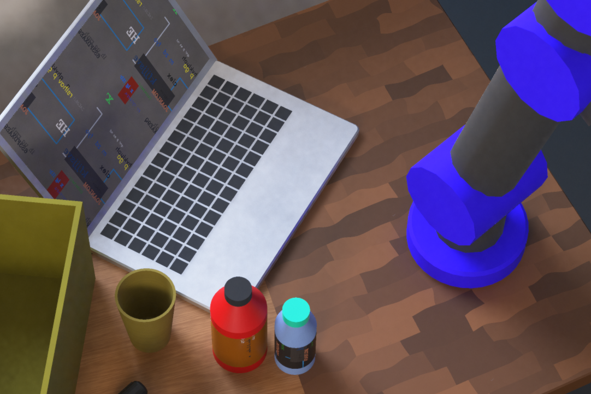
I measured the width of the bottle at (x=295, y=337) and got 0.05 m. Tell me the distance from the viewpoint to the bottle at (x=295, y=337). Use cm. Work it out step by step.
Actual span ≈ 5.0 cm (from the question)
Opposite edges: (274, 336), (315, 336)
Span in the image = 315 - 274 = 41 px
Focal length ≈ 1800 px
Depth = focal length × actual span / span in the image = 1800 × 5.0 / 41 = 219.5 cm
